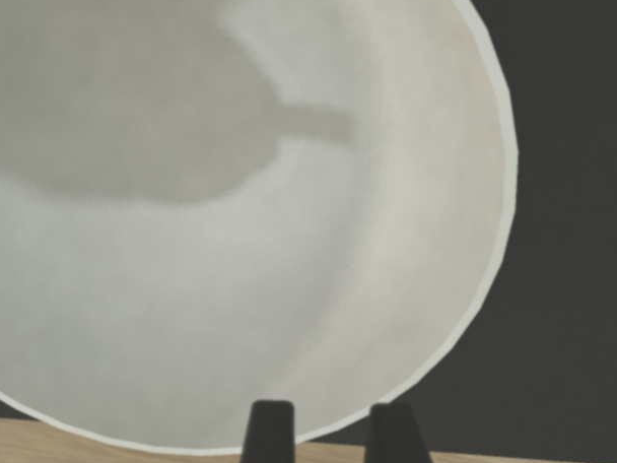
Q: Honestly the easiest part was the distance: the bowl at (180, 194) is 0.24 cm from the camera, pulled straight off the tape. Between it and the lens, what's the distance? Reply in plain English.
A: 0.24 cm can't be right. It looks like about 0.242 metres.
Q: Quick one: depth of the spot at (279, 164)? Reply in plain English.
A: It's 0.236 metres away.
